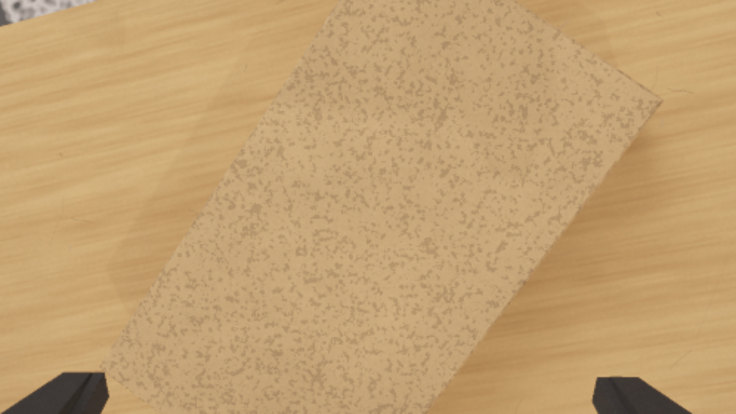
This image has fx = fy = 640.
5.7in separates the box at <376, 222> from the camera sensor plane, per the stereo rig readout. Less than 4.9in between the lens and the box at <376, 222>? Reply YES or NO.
NO
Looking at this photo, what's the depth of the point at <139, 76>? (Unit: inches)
6.8in from the camera.
